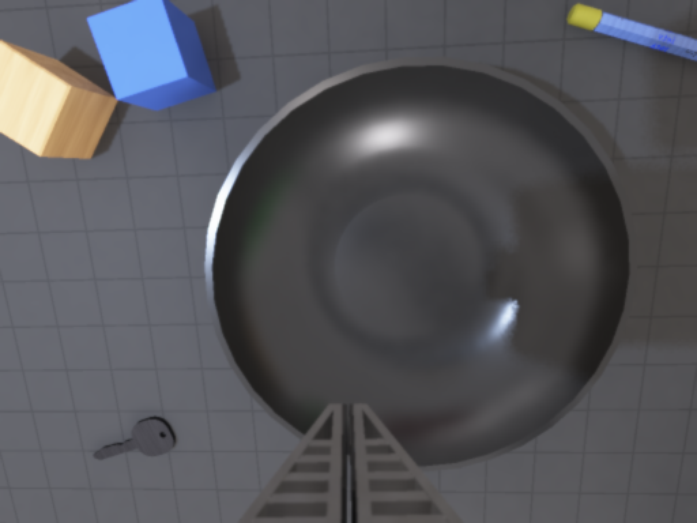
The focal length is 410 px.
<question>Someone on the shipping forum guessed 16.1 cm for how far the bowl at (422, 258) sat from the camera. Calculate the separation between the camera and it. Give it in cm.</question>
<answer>about 20.4 cm</answer>
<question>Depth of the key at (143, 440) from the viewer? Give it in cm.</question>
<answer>about 23.7 cm</answer>
